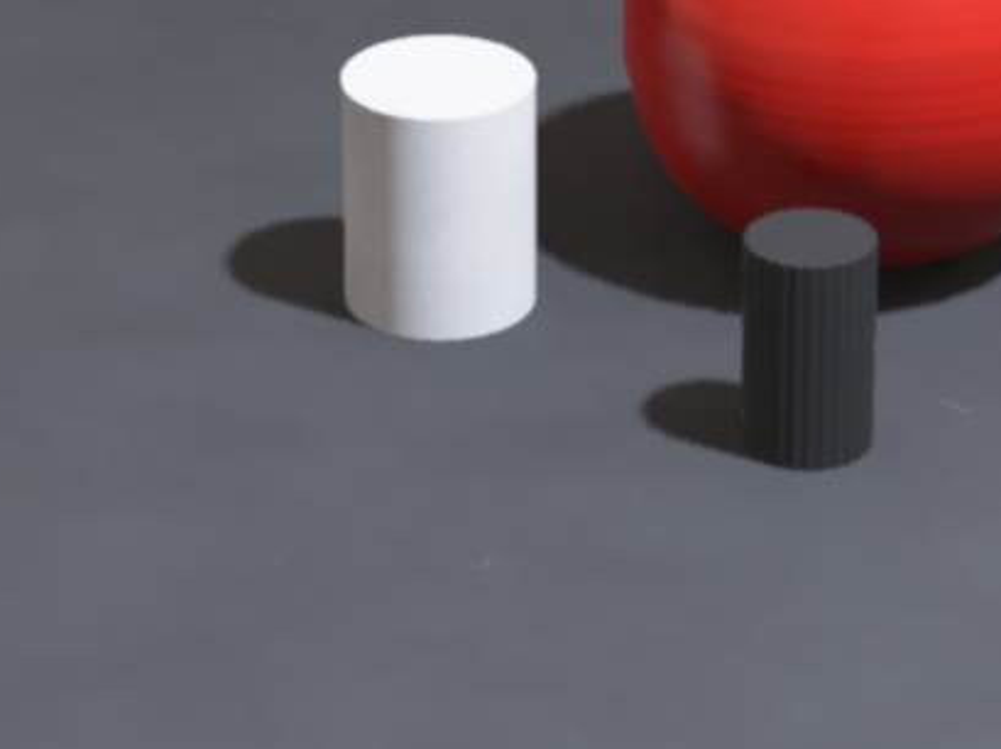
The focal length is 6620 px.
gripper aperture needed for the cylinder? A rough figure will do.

About 0.03 m

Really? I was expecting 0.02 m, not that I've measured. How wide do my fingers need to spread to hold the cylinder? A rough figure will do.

About 0.03 m

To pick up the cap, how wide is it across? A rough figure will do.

About 0.02 m

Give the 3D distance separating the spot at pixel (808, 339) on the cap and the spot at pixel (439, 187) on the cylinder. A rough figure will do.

About 0.06 m

